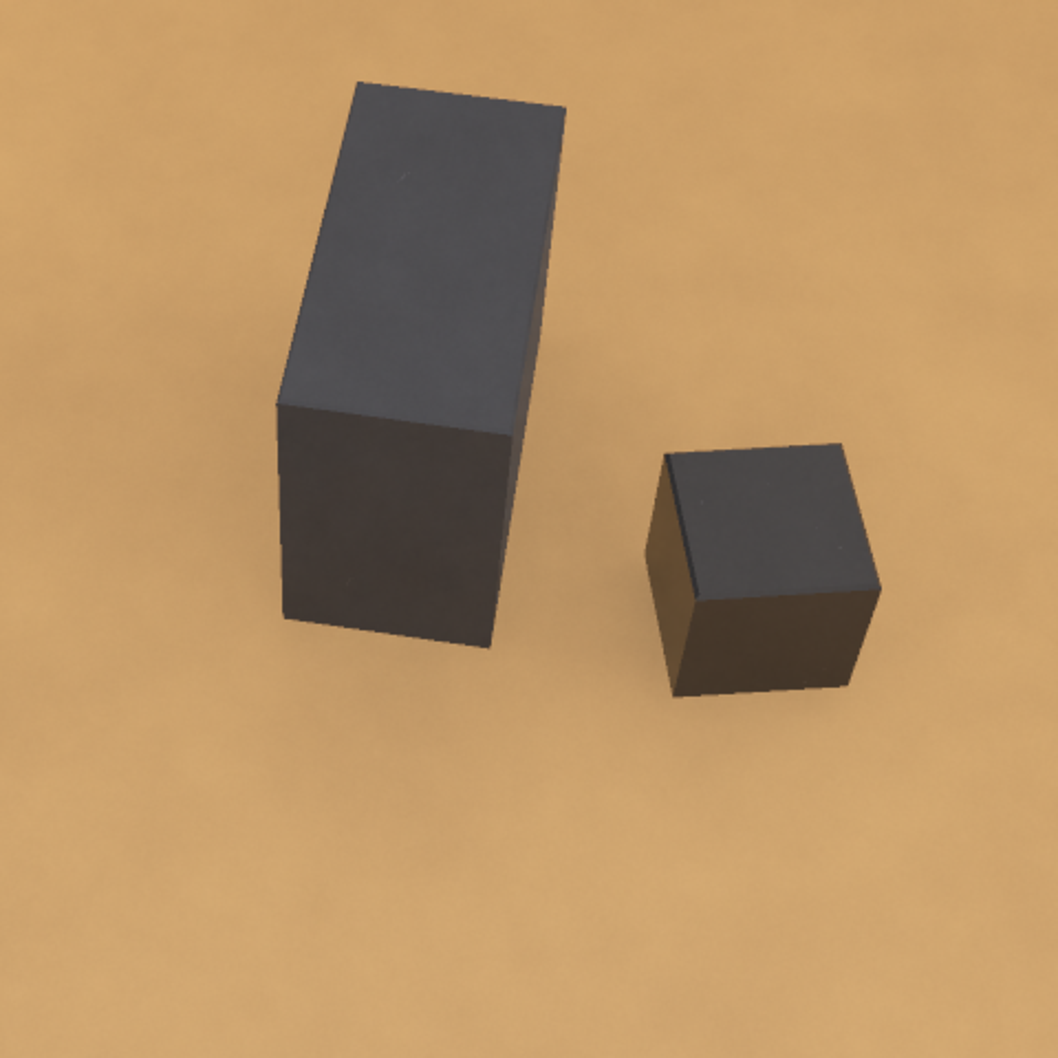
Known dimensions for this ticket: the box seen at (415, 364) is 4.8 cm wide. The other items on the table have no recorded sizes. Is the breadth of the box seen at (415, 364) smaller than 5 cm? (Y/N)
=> Y
